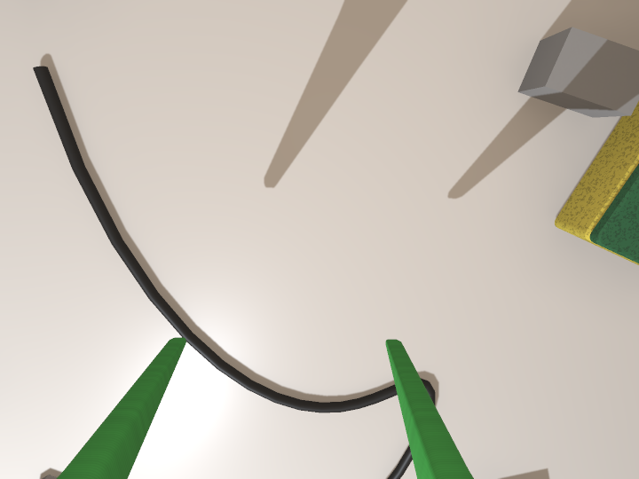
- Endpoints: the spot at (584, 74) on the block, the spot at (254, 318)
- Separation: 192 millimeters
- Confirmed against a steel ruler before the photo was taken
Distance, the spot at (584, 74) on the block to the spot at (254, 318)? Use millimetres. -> 192 millimeters
